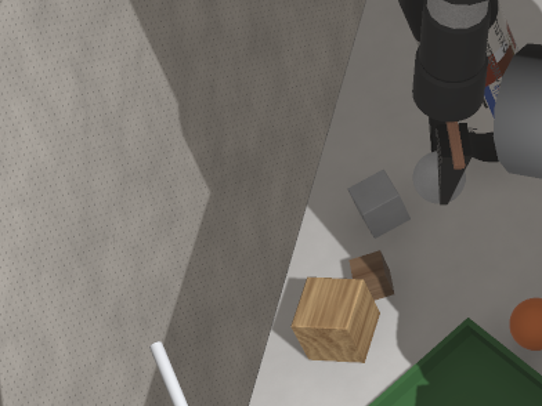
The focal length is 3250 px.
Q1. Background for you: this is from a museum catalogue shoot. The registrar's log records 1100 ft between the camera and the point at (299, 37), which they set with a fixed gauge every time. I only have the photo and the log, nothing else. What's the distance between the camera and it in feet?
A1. I think there's been a mix-up: it looks like 11.5 ft, not 1100 ft.

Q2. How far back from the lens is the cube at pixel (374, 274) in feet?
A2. 8.8 ft

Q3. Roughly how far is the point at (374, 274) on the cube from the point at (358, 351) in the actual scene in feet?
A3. 0.2 ft

